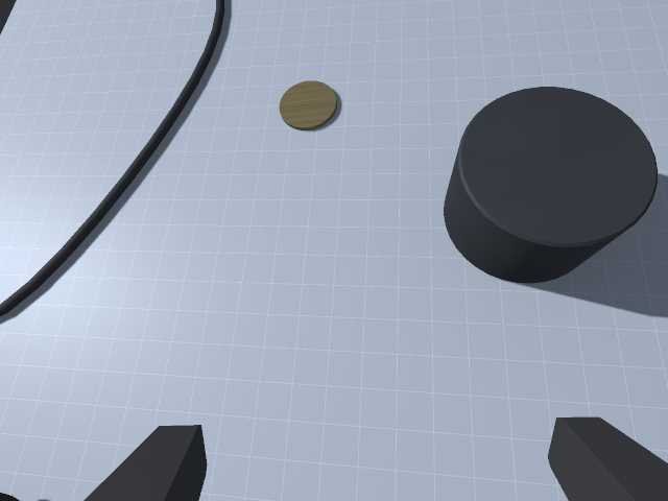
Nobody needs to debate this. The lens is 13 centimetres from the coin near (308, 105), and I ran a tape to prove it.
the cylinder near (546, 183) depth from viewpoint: 8 centimetres
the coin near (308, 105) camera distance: 13 centimetres
